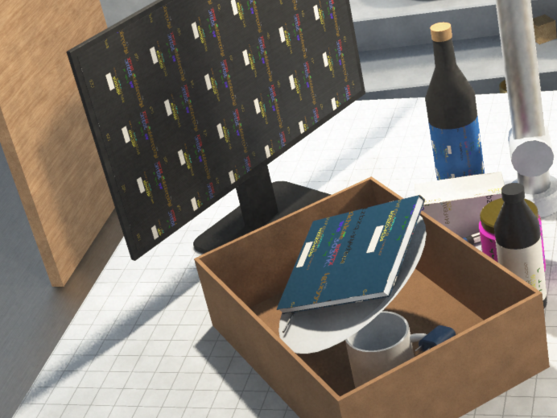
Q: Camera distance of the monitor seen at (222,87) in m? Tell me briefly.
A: About 1.86 metres.
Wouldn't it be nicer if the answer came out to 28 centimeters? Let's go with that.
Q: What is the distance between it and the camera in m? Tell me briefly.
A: Looks like 1.86 metres.
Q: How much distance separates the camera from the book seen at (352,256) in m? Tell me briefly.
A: Roughly 1.64 metres.
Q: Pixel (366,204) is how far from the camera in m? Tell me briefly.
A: Somewhere near 1.86 metres.
